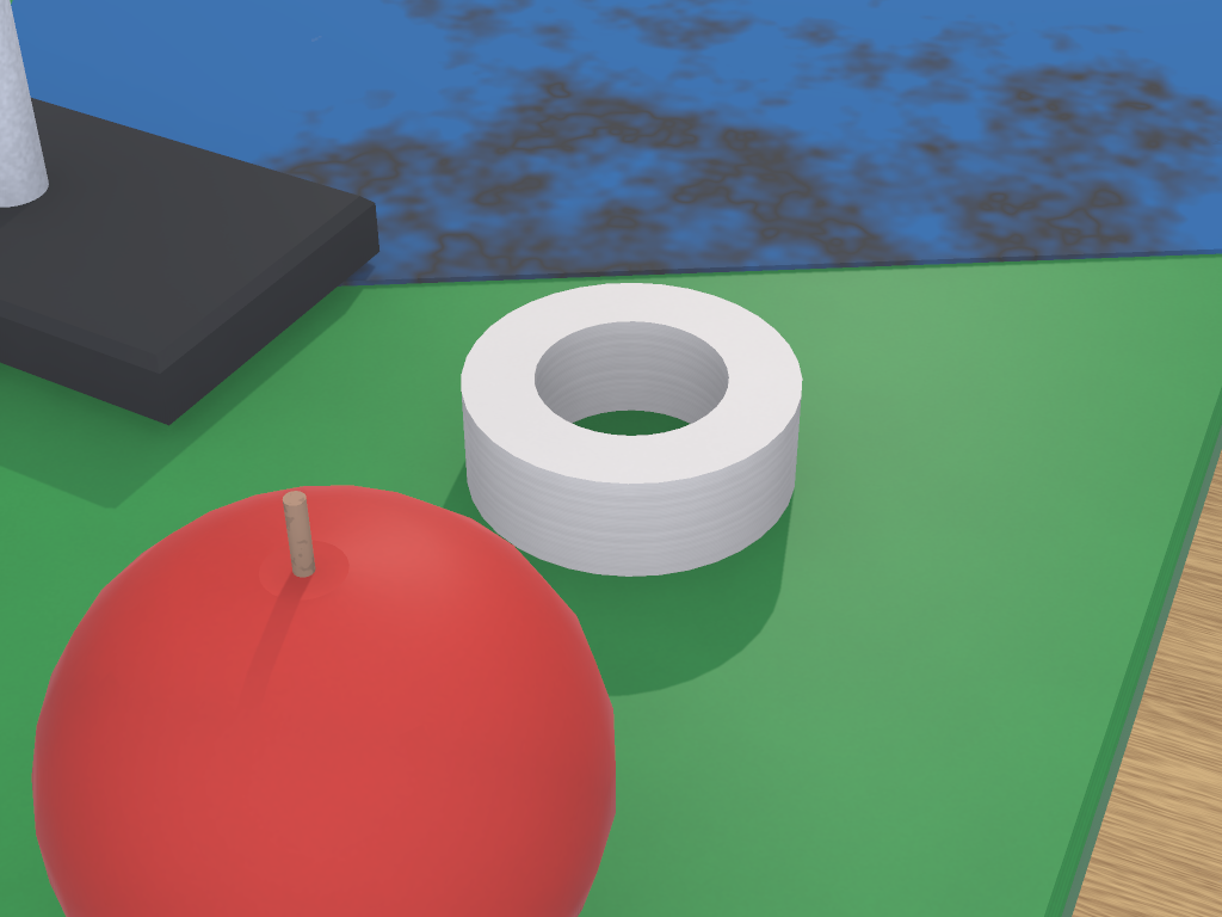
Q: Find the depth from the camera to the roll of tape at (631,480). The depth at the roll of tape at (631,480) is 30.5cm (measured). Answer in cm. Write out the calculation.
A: Depth: about 30.5 cm, as given
So the depth is 30.5 cm.
